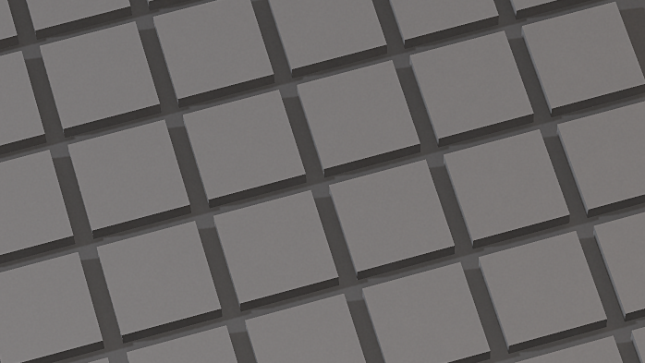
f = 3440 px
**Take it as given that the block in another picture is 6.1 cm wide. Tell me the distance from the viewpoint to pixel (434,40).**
56 cm

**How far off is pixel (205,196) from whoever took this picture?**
54.9 cm

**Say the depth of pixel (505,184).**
54.5 cm

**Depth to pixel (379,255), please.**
54 cm

